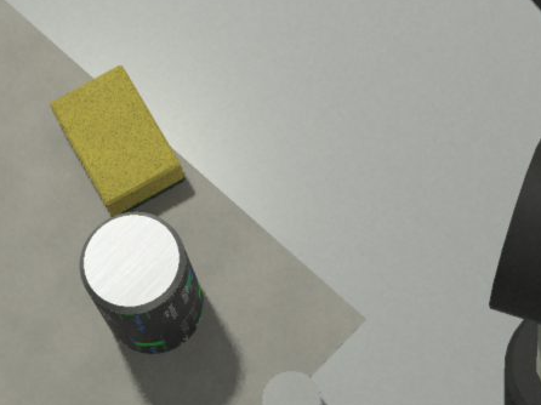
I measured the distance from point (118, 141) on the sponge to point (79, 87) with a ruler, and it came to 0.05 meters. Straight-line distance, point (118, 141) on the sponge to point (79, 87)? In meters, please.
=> 0.05
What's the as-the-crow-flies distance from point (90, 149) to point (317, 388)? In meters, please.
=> 0.23
